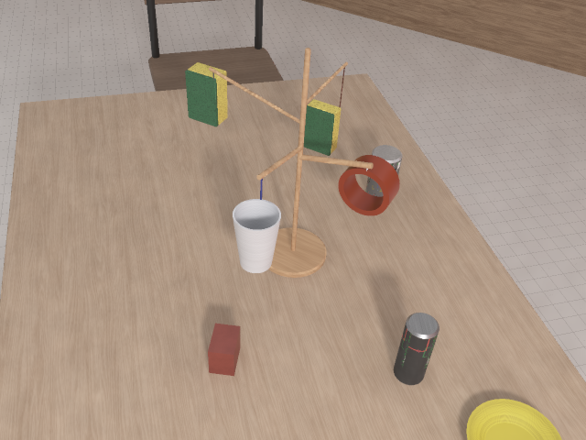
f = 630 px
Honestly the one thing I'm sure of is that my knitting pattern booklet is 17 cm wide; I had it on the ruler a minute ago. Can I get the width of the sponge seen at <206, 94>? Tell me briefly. I'd say 7.4 cm.
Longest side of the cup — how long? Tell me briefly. around 12.2 cm
